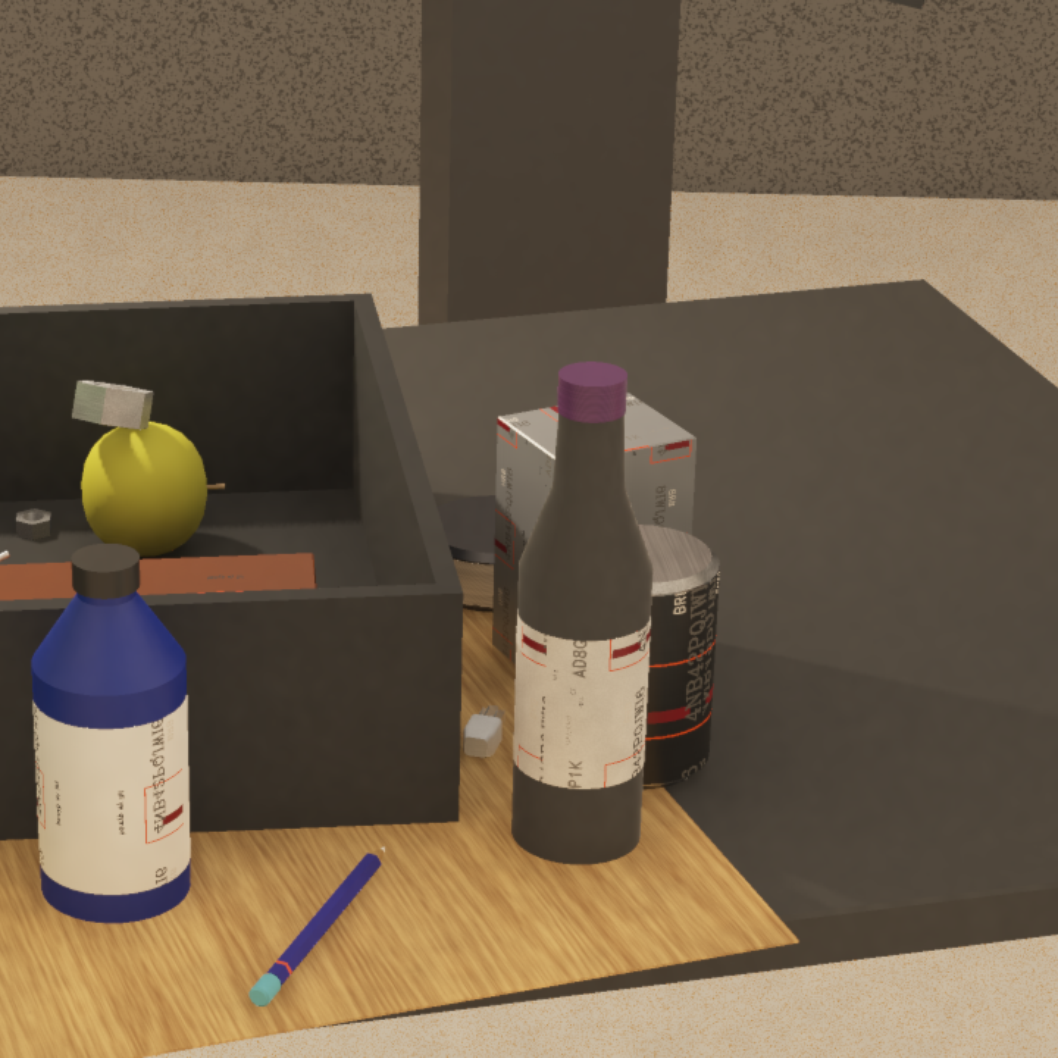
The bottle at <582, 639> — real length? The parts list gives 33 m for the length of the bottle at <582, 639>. I think there's been a mix-up: it looks like 0.24 m, not 33 m.
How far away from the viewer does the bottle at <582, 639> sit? 1.4 m
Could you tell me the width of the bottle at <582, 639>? 0.06 m
